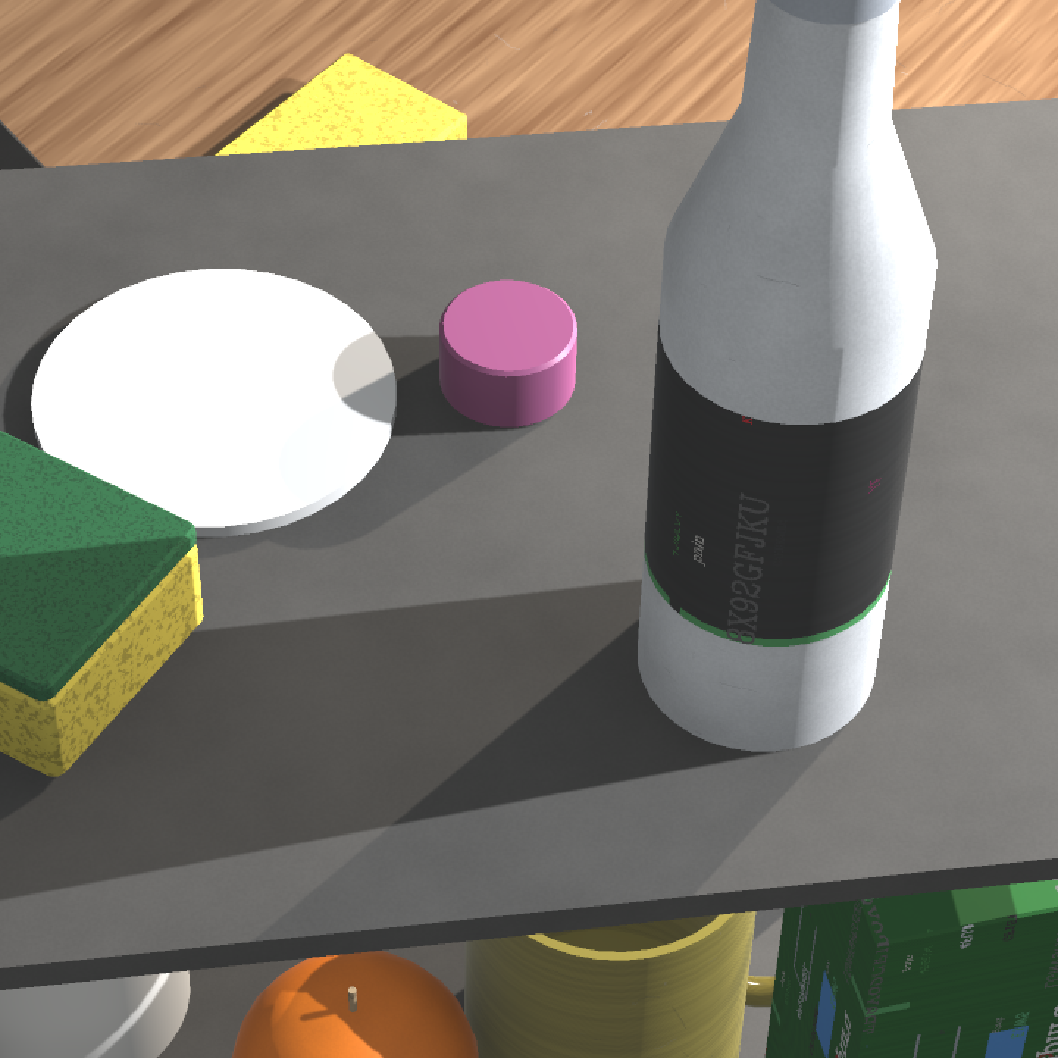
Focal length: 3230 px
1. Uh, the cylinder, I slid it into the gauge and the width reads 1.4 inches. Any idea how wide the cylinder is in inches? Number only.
1.4
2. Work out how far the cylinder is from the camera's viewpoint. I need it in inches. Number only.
33.4
